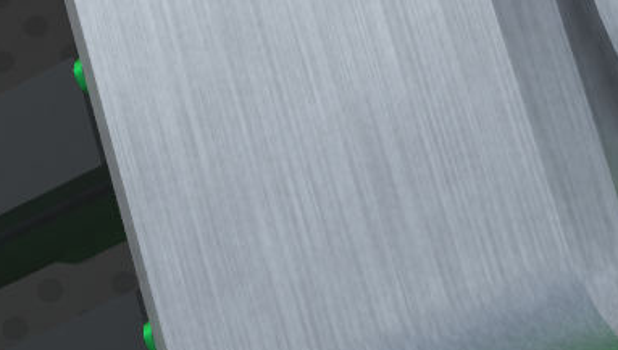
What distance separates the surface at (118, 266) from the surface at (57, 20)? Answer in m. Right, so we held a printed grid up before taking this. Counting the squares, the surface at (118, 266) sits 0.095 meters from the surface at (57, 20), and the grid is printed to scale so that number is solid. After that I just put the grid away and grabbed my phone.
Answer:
0.095 meters
